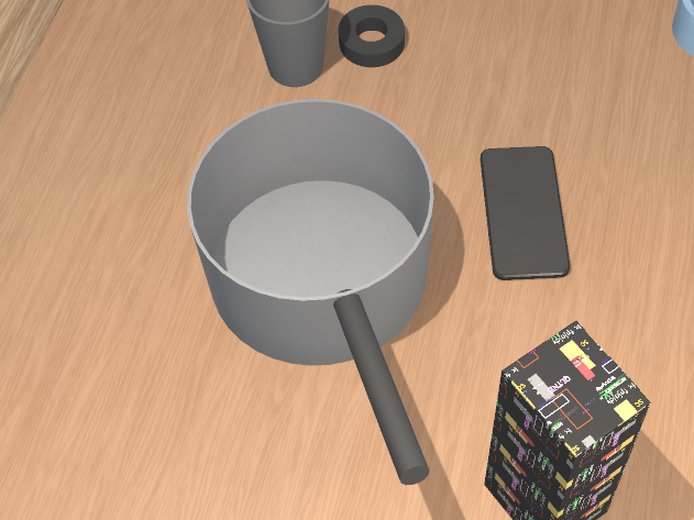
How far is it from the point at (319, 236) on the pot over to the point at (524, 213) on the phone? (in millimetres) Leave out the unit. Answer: 187
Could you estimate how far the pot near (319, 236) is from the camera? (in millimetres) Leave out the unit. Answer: 1118
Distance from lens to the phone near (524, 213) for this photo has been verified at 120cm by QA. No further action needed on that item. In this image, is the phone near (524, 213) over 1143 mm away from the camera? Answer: Yes.
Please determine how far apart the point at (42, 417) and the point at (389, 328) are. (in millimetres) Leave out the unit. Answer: 319
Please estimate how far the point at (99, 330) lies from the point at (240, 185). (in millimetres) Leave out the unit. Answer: 189
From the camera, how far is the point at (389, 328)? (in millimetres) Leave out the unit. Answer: 1119
